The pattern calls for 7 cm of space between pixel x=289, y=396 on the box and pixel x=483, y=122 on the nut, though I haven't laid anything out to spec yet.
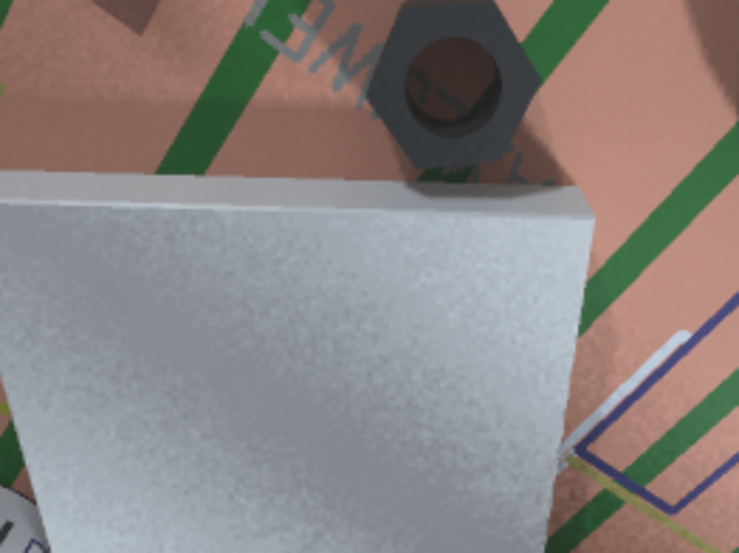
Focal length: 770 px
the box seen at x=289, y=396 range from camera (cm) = 19
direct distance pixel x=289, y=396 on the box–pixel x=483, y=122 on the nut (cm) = 8
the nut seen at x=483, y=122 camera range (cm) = 17
